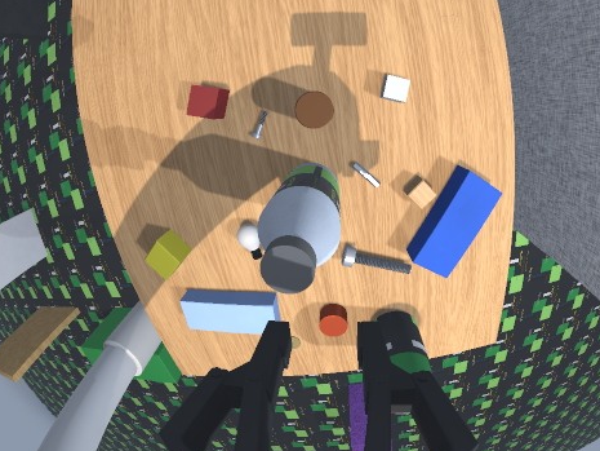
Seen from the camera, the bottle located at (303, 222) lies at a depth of 17.7 centimetres.
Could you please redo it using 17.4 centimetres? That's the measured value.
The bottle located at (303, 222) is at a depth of 17.4 centimetres.
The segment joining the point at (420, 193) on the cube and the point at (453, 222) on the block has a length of 4.6 centimetres.
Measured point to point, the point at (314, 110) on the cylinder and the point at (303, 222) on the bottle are 10.2 centimetres apart.
